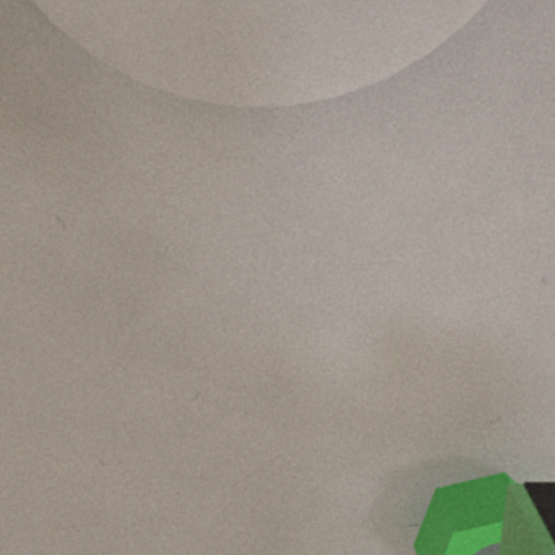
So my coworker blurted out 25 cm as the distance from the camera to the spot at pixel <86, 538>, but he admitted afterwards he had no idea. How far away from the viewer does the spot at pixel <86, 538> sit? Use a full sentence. Seen from the camera, the spot at pixel <86, 538> lies at a depth of 26 cm.
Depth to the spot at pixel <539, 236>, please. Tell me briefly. The depth at the spot at pixel <539, 236> is 23 cm.
